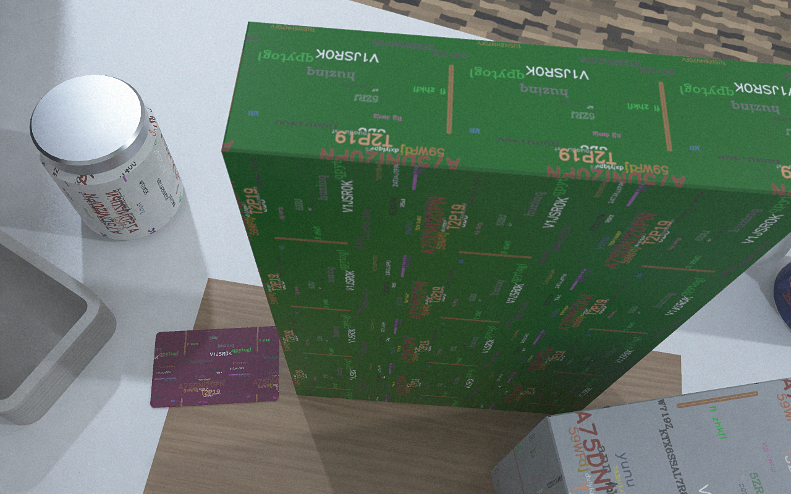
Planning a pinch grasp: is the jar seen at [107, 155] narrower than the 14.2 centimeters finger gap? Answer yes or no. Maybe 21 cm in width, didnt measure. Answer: yes
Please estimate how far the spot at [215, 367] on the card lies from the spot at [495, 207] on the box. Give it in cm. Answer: 31.2 centimeters
